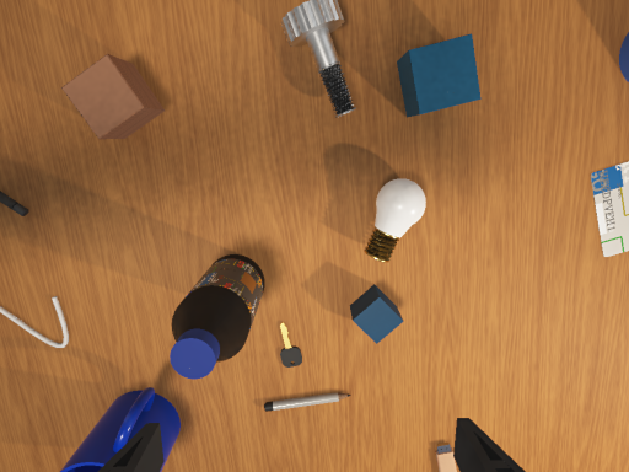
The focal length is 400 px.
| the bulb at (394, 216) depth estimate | 344 millimeters |
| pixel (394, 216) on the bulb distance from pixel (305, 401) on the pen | 222 millimeters |
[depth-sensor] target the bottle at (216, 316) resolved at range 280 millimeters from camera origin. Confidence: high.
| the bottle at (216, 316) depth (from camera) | 280 millimeters |
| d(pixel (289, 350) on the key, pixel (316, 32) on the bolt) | 292 millimeters |
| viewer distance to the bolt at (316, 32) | 309 millimeters |
